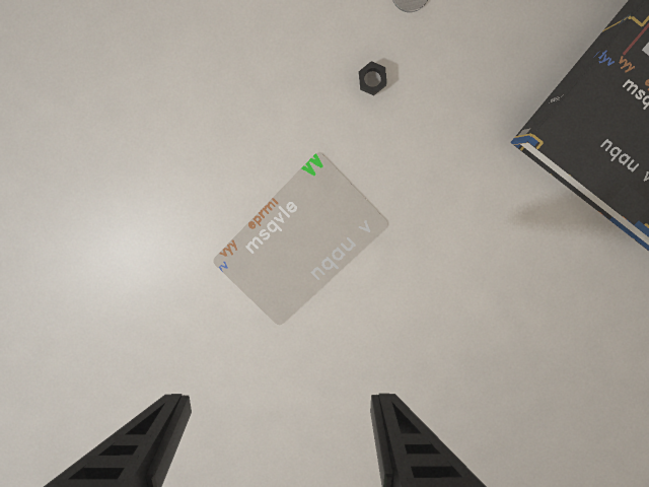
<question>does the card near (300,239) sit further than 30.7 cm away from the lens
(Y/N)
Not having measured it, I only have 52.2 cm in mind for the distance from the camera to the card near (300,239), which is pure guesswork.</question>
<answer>N</answer>
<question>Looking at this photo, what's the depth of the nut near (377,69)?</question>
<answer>18.4 cm</answer>
